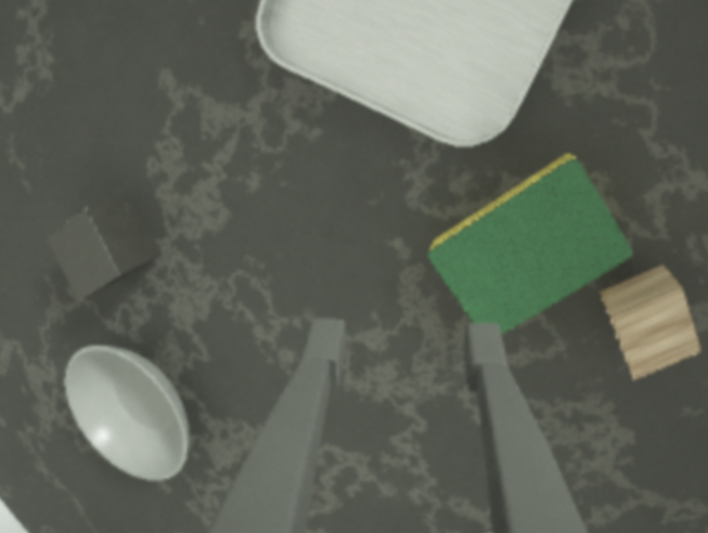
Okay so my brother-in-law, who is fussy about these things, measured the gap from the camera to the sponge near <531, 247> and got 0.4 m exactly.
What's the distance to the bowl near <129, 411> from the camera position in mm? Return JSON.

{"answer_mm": 628}

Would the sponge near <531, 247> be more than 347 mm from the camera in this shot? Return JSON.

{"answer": true}

